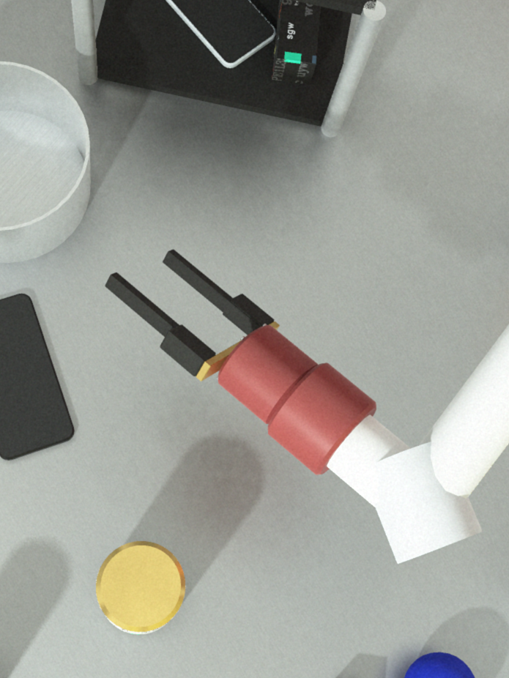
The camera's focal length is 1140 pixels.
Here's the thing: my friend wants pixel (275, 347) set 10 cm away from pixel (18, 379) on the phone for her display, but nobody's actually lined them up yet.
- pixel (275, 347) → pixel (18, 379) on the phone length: 32.2 cm
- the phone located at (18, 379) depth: 108 cm
